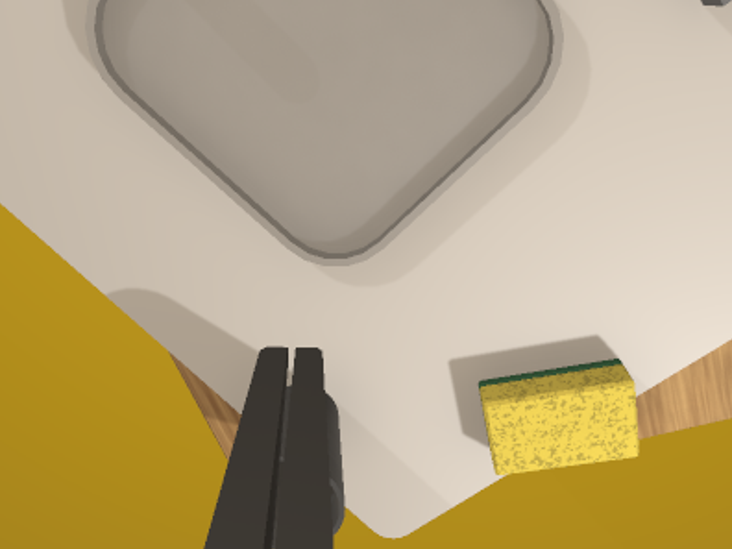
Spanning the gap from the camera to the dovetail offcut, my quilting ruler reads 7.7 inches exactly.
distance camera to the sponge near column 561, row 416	14.8 inches
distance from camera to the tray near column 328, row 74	13 inches
